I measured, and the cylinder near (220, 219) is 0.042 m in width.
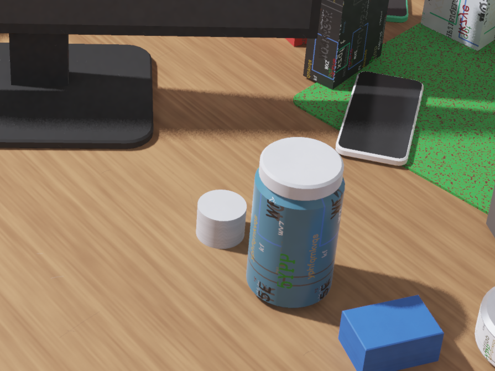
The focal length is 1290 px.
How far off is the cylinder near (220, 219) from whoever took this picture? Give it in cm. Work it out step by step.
Physical span ≈ 4.2 cm (from the question)
Opposite edges: (197, 217), (245, 220)
Apparent span = √((245 − 197)² + (220 − 217)²) = 48 px
Depth = focal length × physical span ÷ apparent span = 1290 × 4.2 ÷ 48 = 112.9 cm
